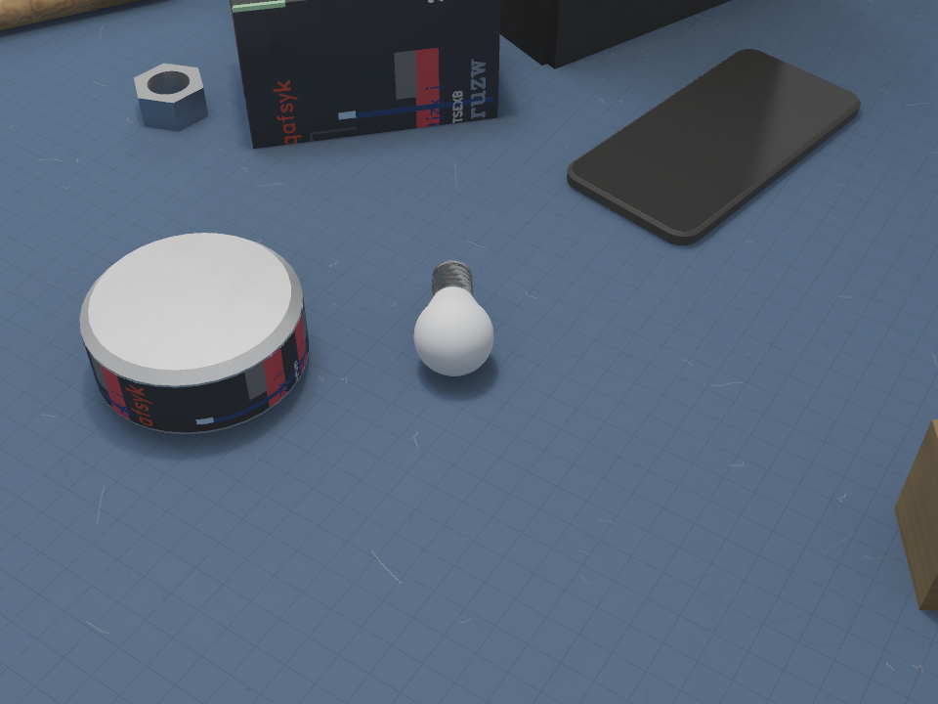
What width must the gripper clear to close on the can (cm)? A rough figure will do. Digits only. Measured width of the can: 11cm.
11

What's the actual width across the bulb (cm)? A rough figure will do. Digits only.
4

